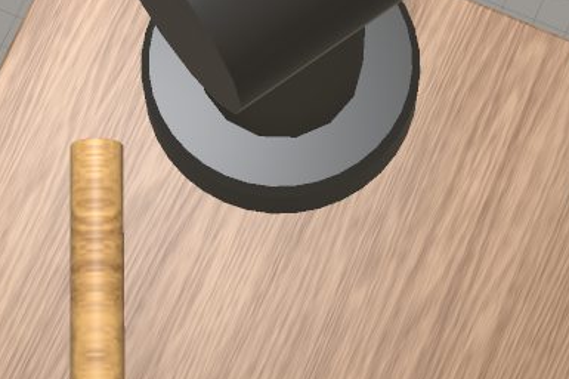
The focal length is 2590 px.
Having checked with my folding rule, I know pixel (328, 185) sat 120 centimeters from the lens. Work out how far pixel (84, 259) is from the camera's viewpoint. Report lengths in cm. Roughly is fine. About 120 centimeters
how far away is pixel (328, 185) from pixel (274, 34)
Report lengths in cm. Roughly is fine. About 18 centimeters
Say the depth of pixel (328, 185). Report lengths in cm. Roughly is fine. 120 centimeters
